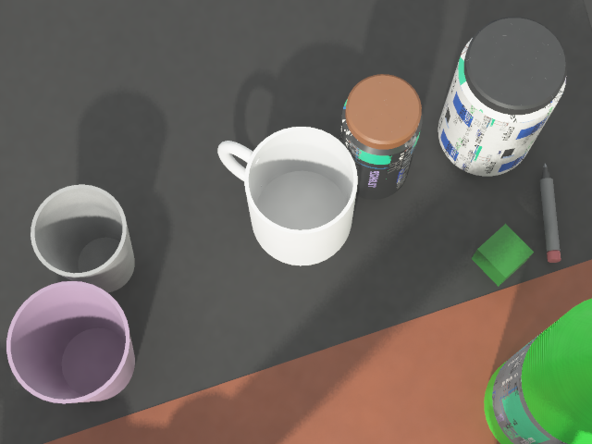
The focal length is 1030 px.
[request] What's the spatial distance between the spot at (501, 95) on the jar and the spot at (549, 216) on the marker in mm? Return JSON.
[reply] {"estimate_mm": 164}
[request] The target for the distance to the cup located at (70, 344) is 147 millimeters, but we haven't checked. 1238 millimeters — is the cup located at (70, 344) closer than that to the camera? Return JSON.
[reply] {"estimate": true}
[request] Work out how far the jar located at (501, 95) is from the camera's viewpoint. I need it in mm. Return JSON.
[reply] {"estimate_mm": 766}
